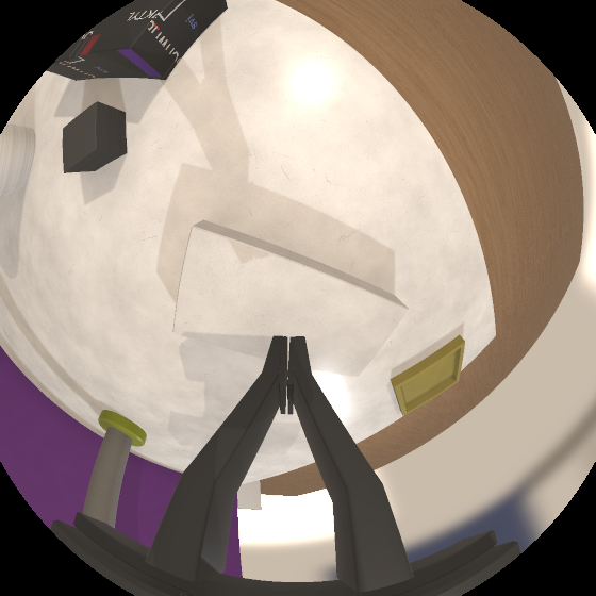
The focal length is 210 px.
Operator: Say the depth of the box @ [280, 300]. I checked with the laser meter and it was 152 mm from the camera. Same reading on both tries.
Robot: Using the given value, 152 mm.
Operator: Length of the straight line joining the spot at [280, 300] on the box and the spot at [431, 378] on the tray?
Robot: Straight line: 304 mm.
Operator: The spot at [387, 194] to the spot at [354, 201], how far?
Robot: Straight line: 31 mm.
